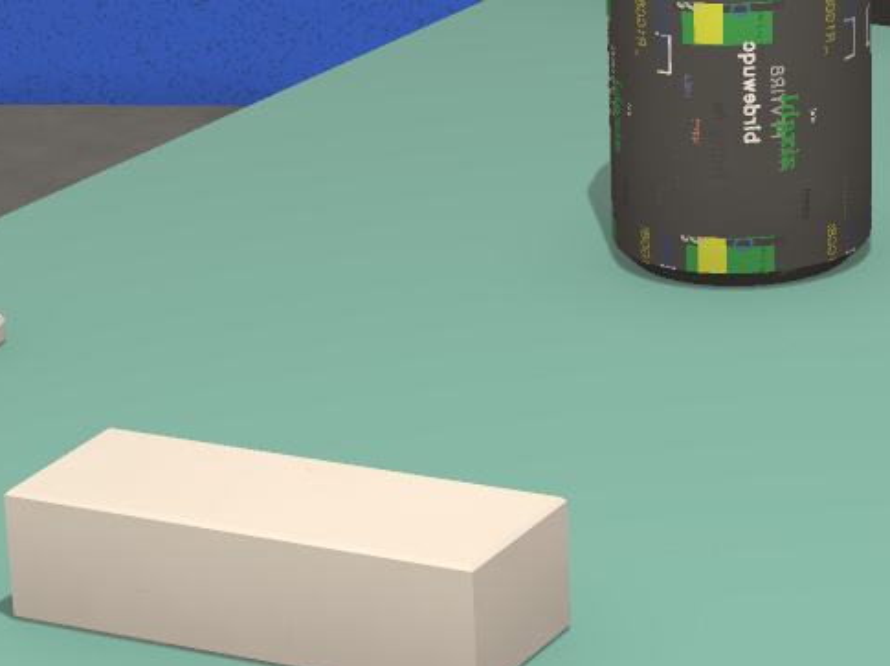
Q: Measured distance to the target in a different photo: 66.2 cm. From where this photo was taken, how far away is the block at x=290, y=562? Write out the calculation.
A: Real size ≈ 14.0 cm
Endpoints: (6, 520), (570, 607)
Size in the image = √((570 - 6)² + (607 - 520)²) = 571 px
Focal length ≈ 4560 px
Depth = focal length · real size / size in the image = 4560 · 14.0 / 571 = 111.8 cm
